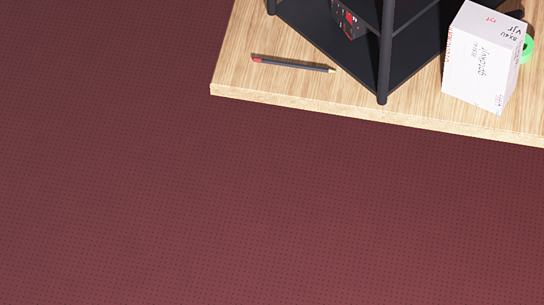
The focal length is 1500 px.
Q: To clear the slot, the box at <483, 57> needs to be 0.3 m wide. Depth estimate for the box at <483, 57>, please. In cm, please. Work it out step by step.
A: Physical size ≈ 11.7 cm
Opposite edges: (447, 43), (518, 71)
Size in the image = √((518 − 447)² + (71 − 43)²) = 76 px
Distance = focal length × physical size / size in the image = 1500 × 11.7 / 76 = 230.9 cm
